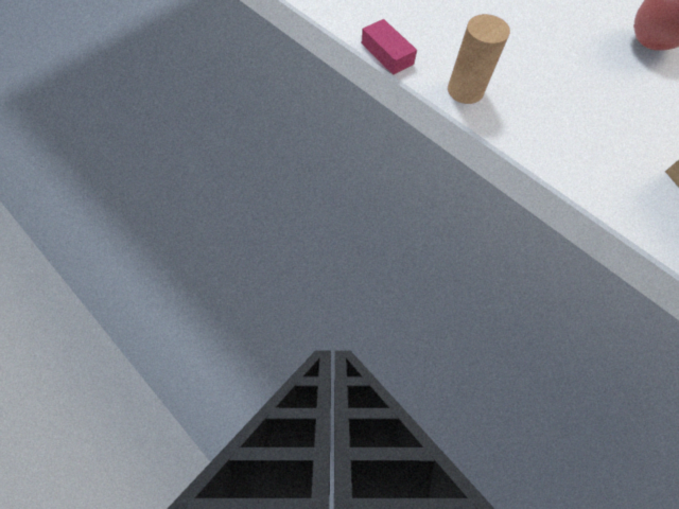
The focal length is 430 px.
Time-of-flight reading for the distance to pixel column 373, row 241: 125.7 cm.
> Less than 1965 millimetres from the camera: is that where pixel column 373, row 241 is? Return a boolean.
true
